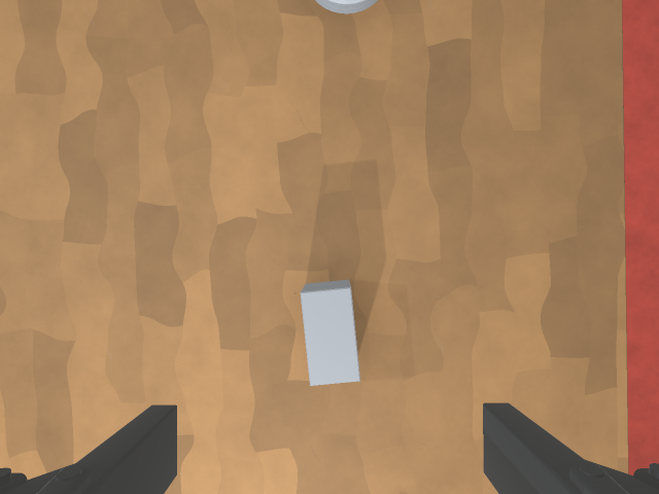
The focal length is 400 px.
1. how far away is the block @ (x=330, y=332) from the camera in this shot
35.4 centimetres.
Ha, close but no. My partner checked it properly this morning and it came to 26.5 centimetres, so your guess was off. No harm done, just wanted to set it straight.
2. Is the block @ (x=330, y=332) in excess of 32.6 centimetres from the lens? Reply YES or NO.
NO.
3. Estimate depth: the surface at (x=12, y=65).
31.1 centimetres.
